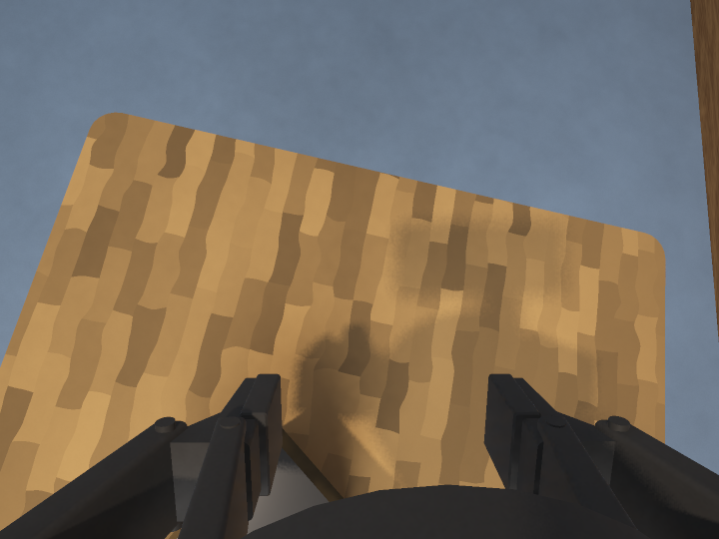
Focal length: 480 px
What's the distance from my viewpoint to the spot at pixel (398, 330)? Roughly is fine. approximately 33 cm
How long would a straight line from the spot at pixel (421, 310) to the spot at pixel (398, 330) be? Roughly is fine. approximately 2 cm
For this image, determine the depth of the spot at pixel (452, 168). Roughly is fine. approximately 37 cm
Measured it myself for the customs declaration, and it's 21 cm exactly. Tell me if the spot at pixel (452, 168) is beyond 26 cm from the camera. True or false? false
